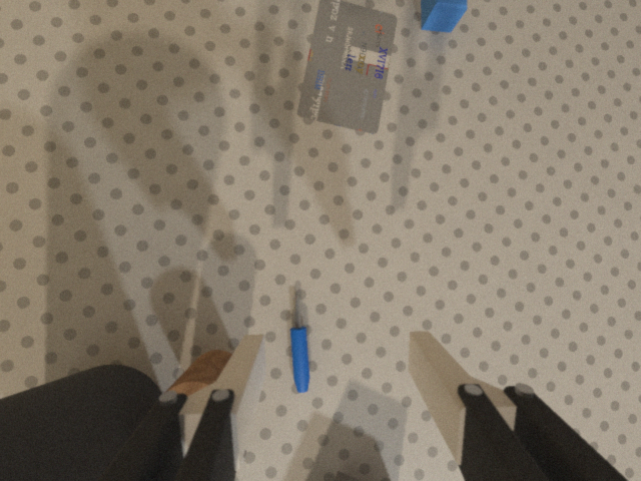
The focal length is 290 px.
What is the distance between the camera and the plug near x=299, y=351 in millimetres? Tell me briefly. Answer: 164 millimeters.
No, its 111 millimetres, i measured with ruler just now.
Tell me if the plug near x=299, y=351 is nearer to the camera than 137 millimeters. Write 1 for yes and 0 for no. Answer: 1
